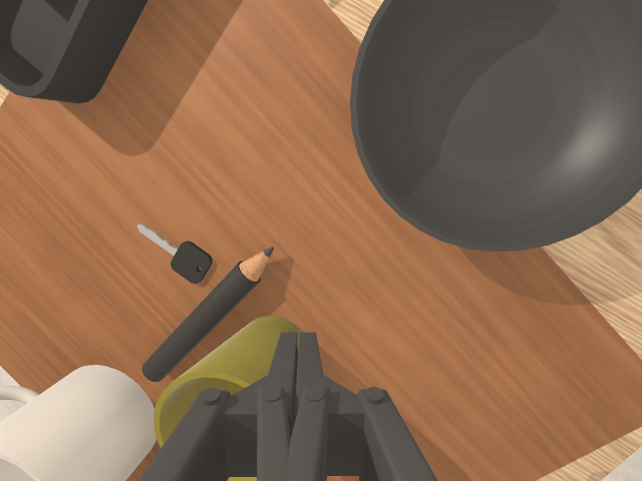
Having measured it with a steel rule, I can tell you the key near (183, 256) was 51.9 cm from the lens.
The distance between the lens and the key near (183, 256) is 51.9 cm.
